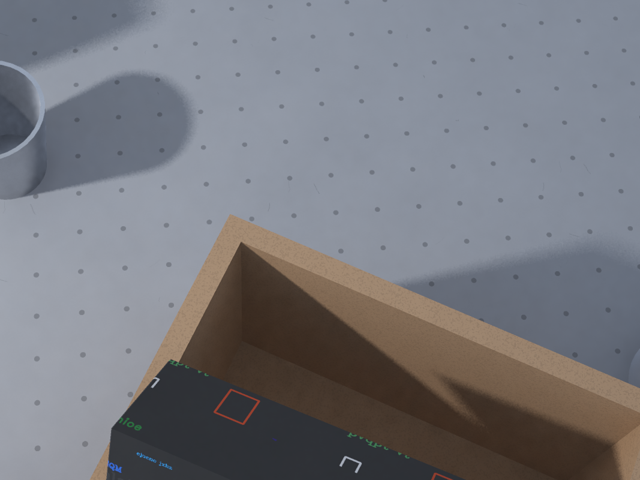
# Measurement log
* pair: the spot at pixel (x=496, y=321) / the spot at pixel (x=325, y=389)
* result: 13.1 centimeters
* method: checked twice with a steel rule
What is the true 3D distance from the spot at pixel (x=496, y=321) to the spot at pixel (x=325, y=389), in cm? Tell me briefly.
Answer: 13.1 centimeters
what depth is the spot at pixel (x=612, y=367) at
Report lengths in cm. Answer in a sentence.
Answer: It's 75.8 centimeters away.
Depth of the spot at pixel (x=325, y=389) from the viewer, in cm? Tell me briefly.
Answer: 73.6 centimeters.
